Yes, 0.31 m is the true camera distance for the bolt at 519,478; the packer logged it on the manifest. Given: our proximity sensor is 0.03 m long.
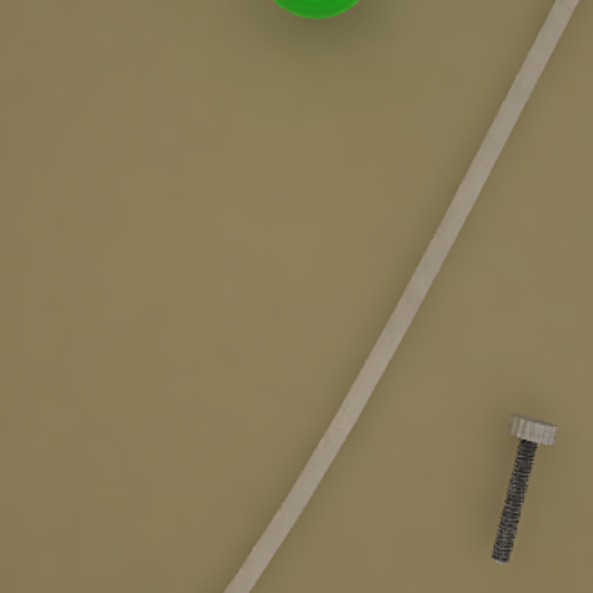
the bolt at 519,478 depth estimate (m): 0.31
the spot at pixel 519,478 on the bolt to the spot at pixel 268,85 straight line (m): 0.19
